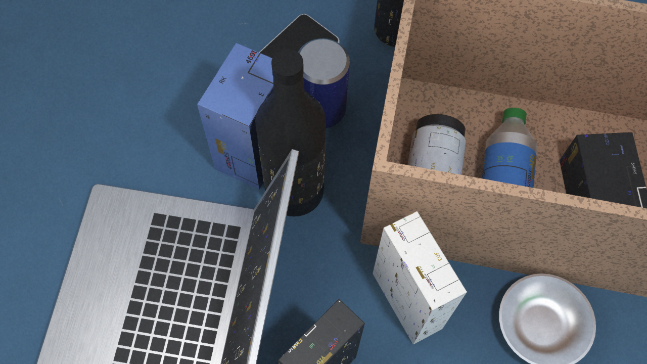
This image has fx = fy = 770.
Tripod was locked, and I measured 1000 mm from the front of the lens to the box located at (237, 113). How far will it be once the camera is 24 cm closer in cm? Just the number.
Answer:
76
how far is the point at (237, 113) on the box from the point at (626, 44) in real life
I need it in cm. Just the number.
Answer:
54.8
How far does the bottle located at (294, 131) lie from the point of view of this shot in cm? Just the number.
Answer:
93.9
